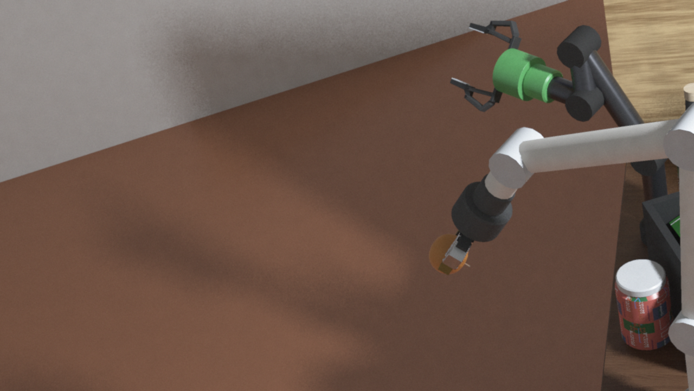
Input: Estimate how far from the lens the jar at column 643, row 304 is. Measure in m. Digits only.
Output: 1.97
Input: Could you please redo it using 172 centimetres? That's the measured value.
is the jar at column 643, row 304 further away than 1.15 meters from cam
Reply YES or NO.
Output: YES
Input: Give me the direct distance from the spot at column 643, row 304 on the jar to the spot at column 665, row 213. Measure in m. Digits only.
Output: 0.16
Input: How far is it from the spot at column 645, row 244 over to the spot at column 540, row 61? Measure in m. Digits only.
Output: 0.33
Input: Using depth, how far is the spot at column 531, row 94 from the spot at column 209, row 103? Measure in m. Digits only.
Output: 2.13
